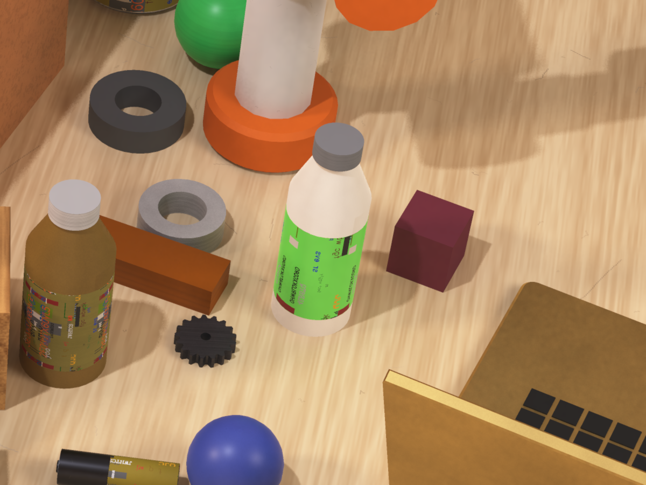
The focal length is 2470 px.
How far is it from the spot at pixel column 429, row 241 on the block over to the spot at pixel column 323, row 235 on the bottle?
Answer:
0.11m
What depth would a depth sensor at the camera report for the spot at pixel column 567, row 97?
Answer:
1.77m
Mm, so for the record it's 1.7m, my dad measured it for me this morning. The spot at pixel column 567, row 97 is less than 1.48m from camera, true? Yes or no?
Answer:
no
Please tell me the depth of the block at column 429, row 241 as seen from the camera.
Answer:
1.52m
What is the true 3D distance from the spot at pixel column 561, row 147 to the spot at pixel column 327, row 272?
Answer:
0.27m
